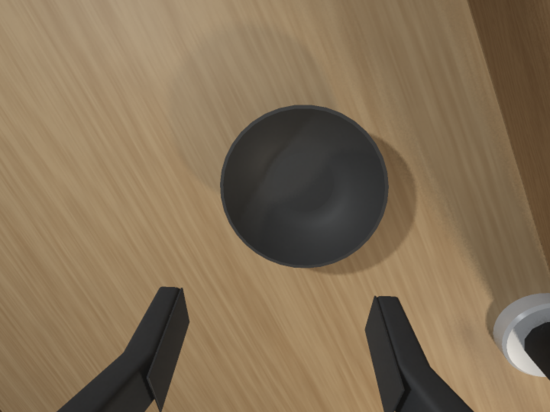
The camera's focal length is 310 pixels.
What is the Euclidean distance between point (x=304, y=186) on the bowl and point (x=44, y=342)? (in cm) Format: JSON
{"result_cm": 42.4}

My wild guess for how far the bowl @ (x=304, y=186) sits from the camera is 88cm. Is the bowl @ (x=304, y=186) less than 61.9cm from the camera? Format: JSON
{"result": true}

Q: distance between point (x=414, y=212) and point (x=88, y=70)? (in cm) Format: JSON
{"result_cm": 36.1}

